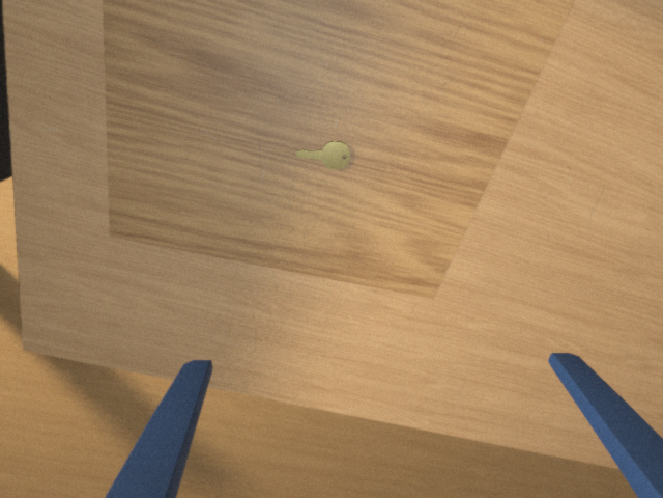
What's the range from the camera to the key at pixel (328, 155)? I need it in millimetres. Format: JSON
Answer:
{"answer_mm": 328}
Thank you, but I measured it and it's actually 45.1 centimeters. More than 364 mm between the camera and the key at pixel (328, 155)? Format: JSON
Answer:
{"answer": true}
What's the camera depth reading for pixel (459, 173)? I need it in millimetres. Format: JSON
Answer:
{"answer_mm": 472}
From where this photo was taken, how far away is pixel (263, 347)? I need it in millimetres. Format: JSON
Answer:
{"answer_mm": 602}
